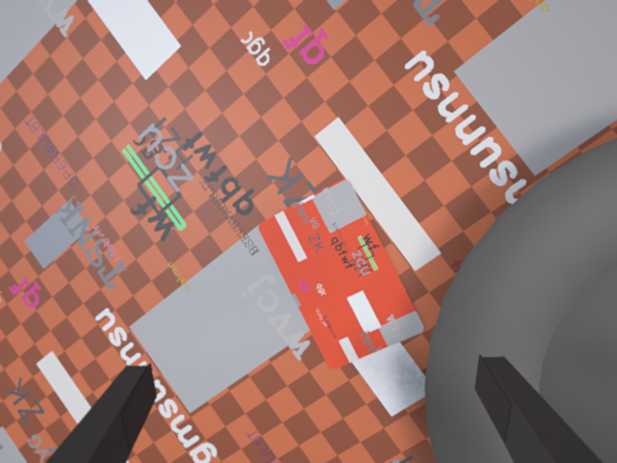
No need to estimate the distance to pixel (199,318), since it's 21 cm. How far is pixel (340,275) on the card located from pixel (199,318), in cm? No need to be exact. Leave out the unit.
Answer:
8
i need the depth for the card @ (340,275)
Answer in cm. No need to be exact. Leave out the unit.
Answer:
19
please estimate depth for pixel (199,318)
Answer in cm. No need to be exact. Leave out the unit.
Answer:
21
